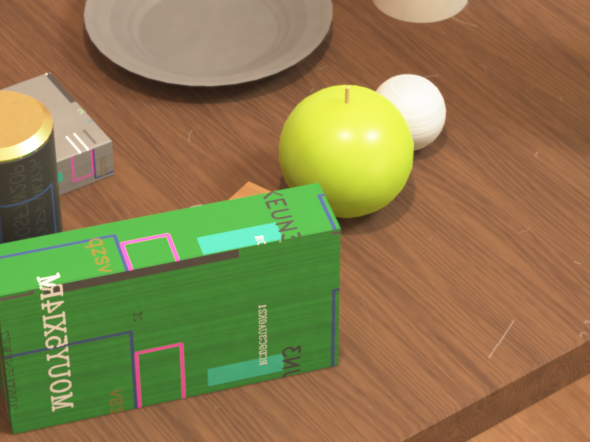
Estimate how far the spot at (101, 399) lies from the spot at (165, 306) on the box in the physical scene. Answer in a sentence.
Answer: The Euclidean distance from the spot at (165, 306) on the box to the spot at (101, 399) measures 6 centimetres.
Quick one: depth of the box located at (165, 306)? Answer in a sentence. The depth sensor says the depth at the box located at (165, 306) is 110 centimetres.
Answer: Relative to the camera, the box located at (165, 306) sits at a depth of 110 centimetres.
